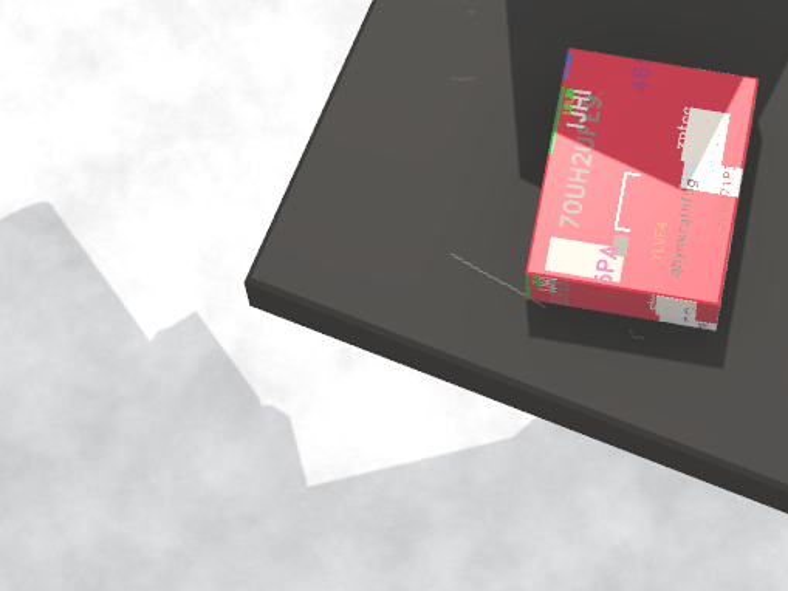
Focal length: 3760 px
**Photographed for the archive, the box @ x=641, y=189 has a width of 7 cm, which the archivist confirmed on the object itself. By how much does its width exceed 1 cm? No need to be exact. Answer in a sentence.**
That comes to 6 cm.

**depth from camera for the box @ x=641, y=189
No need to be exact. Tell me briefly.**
Depth: 135 cm.

